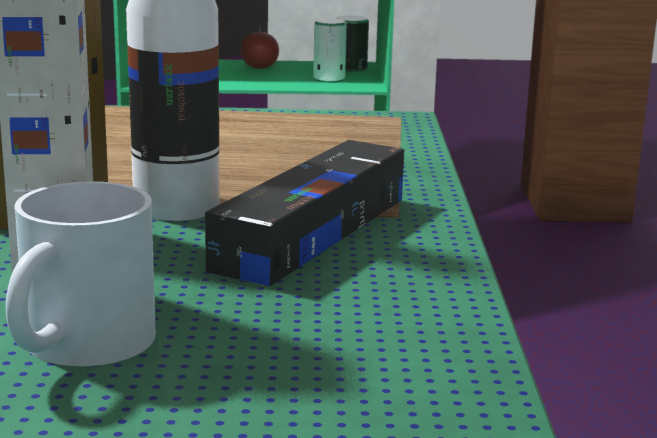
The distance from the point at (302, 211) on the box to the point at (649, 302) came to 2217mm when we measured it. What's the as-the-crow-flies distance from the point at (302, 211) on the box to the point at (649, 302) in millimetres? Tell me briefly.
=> Based on your figure, 2217mm.
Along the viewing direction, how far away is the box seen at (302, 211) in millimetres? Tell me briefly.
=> 682mm from the camera.
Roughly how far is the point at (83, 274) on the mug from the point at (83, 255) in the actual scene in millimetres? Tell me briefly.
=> 10mm
